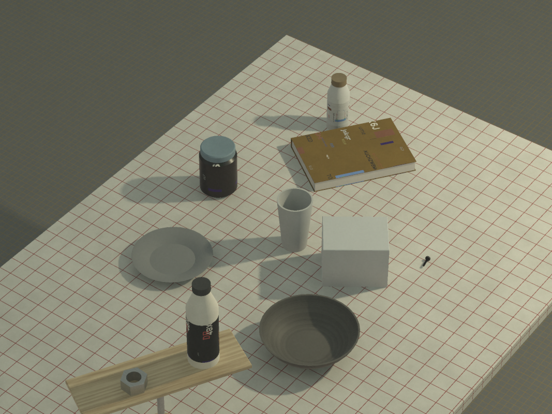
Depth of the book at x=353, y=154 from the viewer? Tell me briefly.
The book at x=353, y=154 sits 3.63 m from the camera.

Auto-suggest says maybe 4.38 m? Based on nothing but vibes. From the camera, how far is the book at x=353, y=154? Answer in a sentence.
The z-distance from the camera to the book at x=353, y=154 is 3.63 m.

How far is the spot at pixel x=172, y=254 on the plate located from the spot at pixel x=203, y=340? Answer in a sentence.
Between the spot at pixel x=172, y=254 on the plate and the spot at pixel x=203, y=340, the distance is 0.47 m.

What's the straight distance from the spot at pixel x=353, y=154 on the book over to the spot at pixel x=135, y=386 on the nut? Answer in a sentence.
The segment joining the spot at pixel x=353, y=154 on the book and the spot at pixel x=135, y=386 on the nut has a length of 0.83 m.

